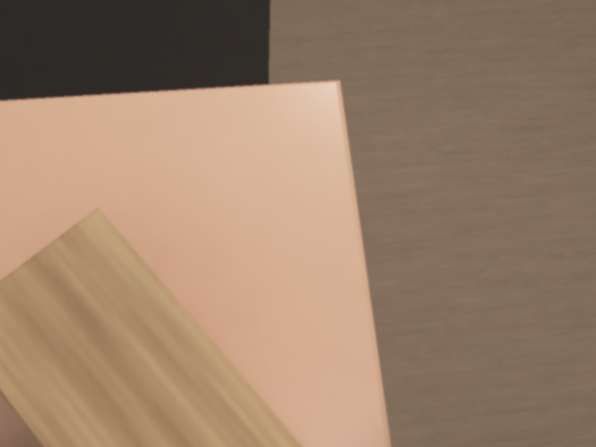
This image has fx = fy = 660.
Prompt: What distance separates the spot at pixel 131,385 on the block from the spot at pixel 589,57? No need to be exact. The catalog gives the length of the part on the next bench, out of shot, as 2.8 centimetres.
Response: Approximately 137 centimetres.

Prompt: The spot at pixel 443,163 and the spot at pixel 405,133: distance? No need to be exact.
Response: Approximately 9 centimetres.

